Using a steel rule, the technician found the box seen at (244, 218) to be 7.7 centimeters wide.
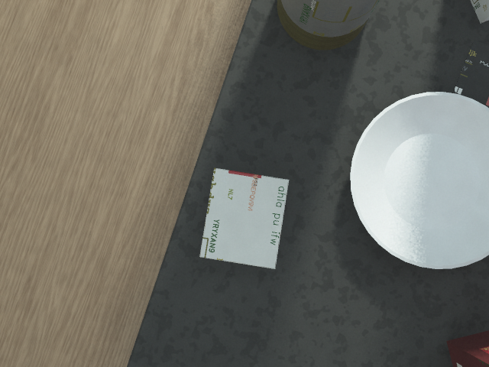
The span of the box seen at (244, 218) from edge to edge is 7.7 centimeters.
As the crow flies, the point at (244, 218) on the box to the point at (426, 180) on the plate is 20.4 centimeters.
